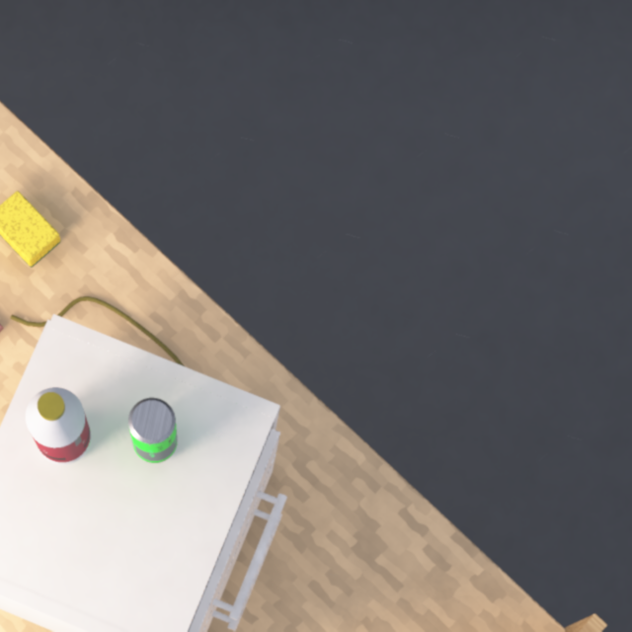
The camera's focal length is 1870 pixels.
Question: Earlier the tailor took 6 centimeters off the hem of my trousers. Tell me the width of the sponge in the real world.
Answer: 6 centimeters wide.

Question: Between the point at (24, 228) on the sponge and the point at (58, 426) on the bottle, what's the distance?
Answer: I'd say 58 centimeters.

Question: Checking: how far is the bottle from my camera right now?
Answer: 206 centimeters or so.

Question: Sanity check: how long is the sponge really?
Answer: Around 9 centimeters, longest side.

